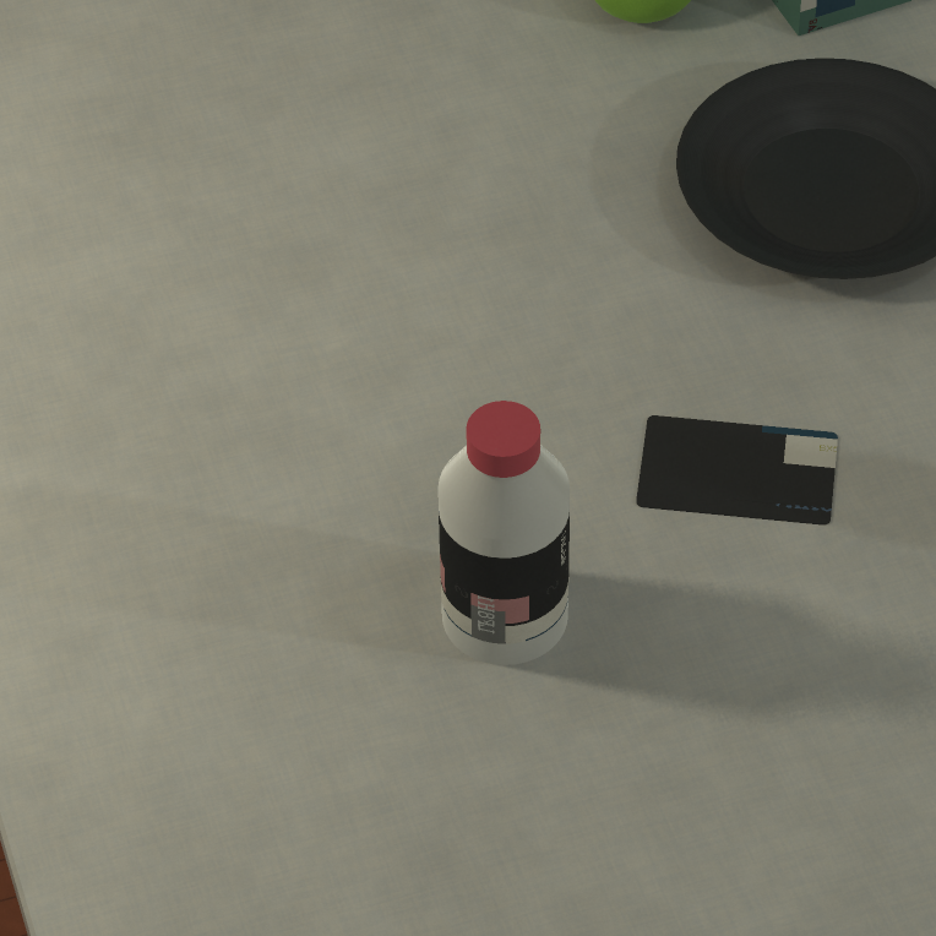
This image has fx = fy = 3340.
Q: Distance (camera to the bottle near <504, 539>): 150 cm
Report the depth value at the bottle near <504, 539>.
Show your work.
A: Distance from the camera = 150.0 cm, as given
Answer: 150.0 cm
